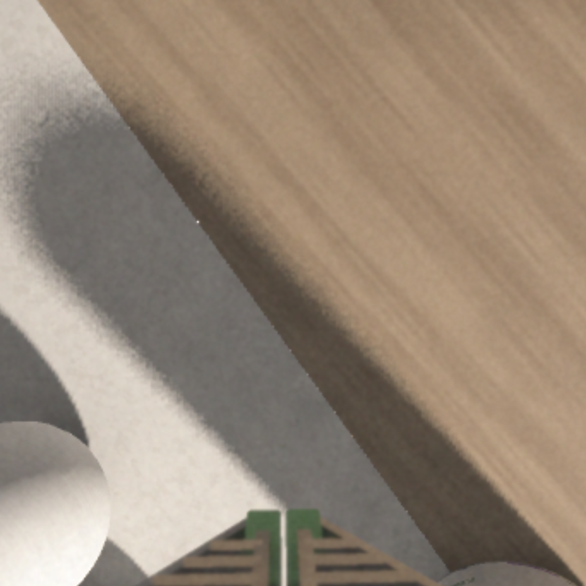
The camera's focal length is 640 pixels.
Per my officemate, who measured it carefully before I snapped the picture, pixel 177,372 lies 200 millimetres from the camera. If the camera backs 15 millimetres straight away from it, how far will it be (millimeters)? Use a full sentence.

That would be 215 millimetres.

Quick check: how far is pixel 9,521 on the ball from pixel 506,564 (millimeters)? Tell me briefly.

Straight-line distance, pixel 9,521 on the ball to pixel 506,564: 138 millimetres.

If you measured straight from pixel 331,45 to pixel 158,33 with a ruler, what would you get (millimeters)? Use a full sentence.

Going straight from pixel 331,45 to pixel 158,33 covers 47 millimetres.

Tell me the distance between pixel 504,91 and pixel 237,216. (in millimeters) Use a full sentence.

The segment joining pixel 504,91 and pixel 237,216 has a length of 77 millimetres.

